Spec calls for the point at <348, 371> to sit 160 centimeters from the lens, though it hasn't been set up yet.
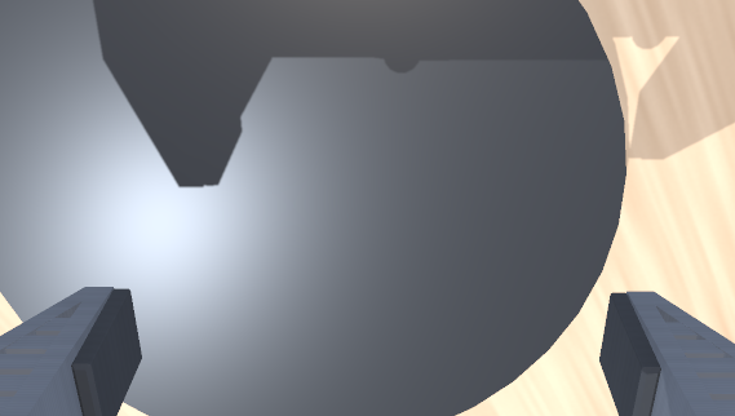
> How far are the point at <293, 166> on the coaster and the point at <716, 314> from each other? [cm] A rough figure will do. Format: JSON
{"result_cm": 8}
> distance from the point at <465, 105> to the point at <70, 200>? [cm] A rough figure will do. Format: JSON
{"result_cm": 6}
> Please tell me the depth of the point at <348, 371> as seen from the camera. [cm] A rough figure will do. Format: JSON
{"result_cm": 14}
